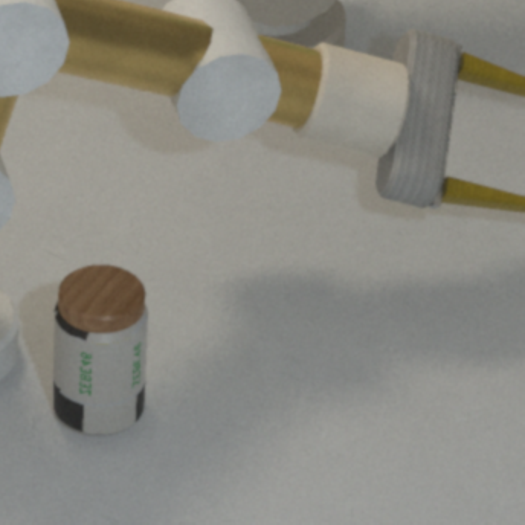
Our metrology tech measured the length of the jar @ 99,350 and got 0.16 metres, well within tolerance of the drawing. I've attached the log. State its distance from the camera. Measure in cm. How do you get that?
Physical size = 16.0 cm (as stated)
Opposite edges: (98, 434), (101, 264)
Size in pixels = sqrt((101 - 98)**2 + (434 - 264)**2) = 170 px
Focal length ~ 3150 px
Distance = focal length * physical size / size in pixels = 3150 * 16.0 / 170 = 296.5 cm
